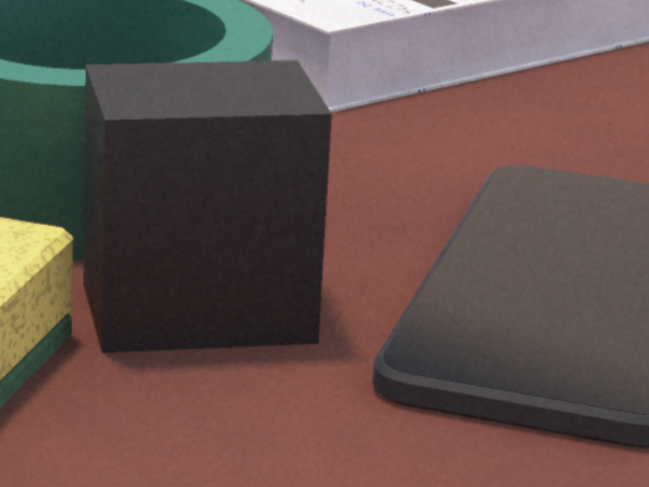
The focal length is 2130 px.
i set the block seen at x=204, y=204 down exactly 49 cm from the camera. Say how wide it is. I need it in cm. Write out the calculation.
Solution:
Distance from the camera ≈ 49.0 cm (as stated)
Opposite edges: (85, 206), (325, 206)
Span in the image = 325 - 85 = 240 px
Actual span = distance from the camera * span in the image / focal length = 49.0 * 240 / 2130 = 5.5 cm
